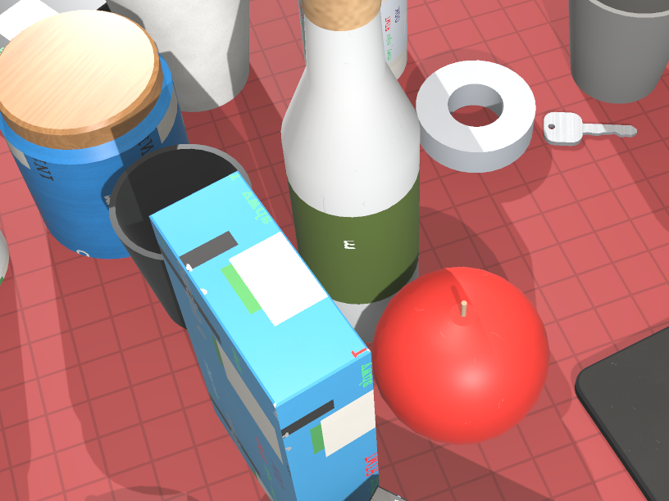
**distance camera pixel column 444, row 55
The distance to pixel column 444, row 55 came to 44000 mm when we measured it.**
That 44000 mm doesn't fit this picture. I'd estimate 697 mm.

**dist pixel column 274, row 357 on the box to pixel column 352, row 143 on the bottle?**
110 mm

